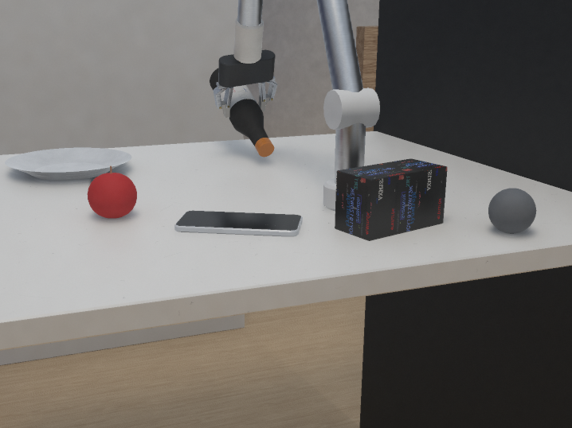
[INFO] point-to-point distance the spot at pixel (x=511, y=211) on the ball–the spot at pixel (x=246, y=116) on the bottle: 0.58 m
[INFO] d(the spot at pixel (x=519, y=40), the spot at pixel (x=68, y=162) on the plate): 0.79 m
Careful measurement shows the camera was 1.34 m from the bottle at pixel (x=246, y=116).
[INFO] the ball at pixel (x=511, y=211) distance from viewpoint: 0.91 m
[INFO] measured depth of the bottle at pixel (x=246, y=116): 1.34 m
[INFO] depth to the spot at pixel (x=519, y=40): 1.23 m
